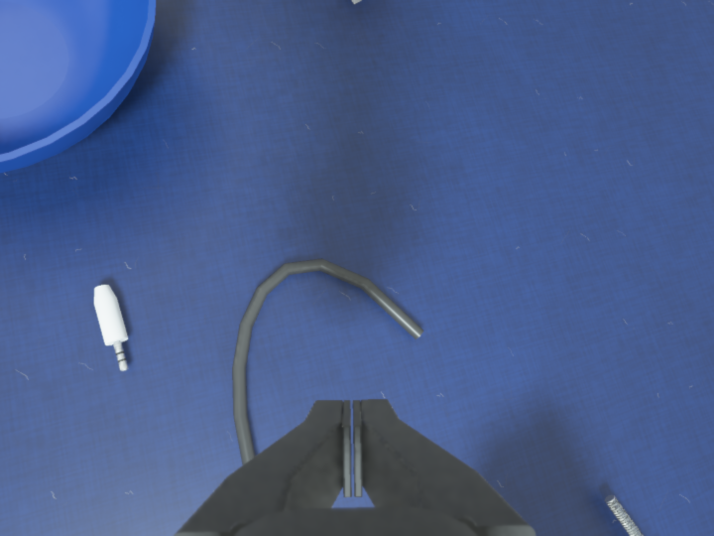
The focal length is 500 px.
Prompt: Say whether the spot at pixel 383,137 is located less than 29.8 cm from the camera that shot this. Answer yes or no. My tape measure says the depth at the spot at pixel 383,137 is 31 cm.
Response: no

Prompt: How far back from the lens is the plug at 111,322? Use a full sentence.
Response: The plug at 111,322 has a depth from the camera of 24.3 cm.

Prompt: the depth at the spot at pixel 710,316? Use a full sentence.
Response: The spot at pixel 710,316 is at a depth of 32.6 cm.

